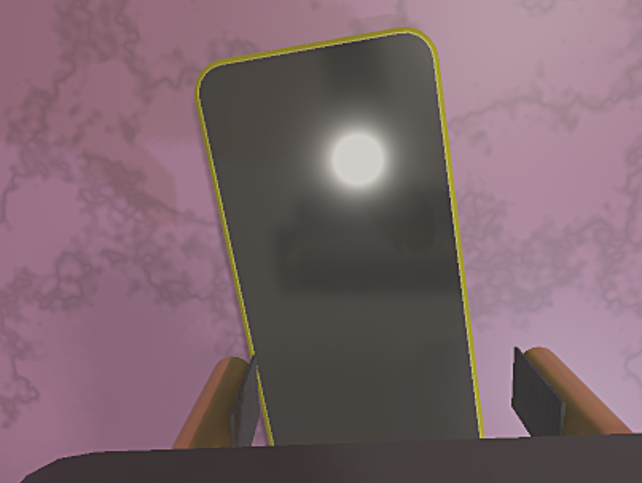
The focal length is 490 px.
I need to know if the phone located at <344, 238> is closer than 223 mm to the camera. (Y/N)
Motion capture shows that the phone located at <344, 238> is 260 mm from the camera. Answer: N.
